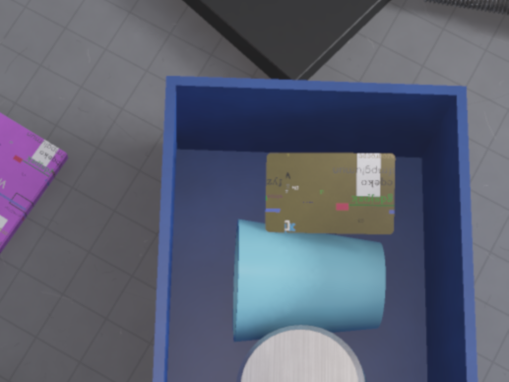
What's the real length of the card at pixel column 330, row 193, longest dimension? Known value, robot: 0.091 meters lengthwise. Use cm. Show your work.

Actual size ≈ 9.1 cm (as stated)
There's nothing to calculate: the length is 9.1 cm.
